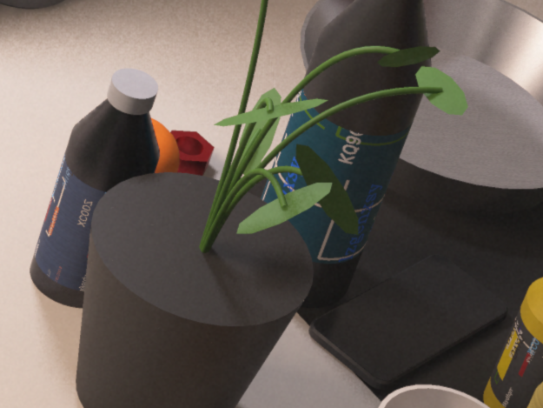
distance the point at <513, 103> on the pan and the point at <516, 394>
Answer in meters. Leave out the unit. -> 0.36
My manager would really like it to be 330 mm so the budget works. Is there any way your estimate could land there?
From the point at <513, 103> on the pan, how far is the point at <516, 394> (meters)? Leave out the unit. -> 0.36
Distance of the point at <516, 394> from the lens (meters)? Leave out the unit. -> 2.19
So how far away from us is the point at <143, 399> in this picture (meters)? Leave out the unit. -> 2.07
